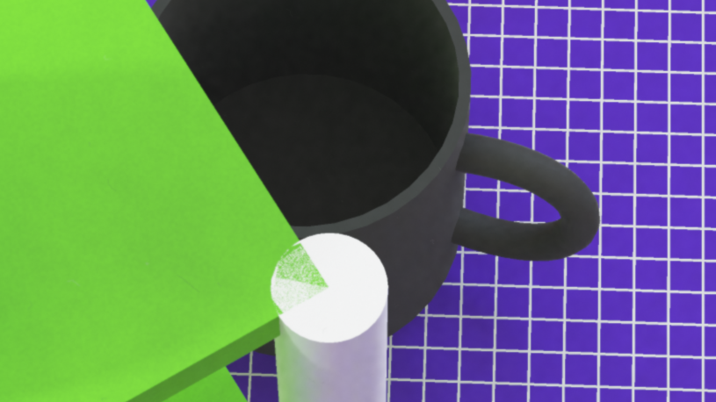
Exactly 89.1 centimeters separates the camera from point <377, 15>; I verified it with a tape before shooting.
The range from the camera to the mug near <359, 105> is 93.4 centimeters.
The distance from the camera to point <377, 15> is 89.1 centimeters.
